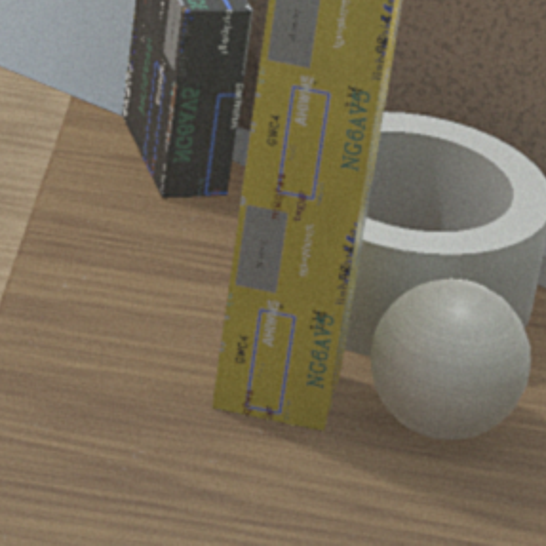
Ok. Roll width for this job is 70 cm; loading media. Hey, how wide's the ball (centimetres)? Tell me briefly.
About 5.5 cm.
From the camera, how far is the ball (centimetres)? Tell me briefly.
Roughly 97.3 cm.
